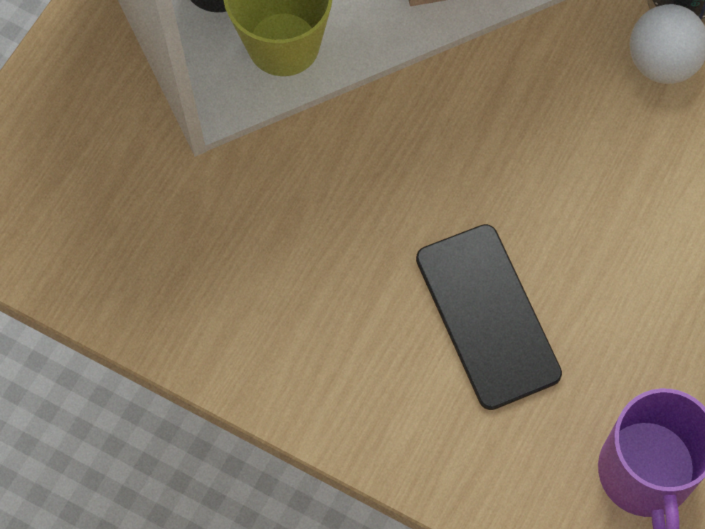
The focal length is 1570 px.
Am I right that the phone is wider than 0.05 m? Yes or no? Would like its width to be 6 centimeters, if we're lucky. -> yes
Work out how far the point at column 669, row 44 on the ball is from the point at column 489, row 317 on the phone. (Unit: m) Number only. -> 0.27
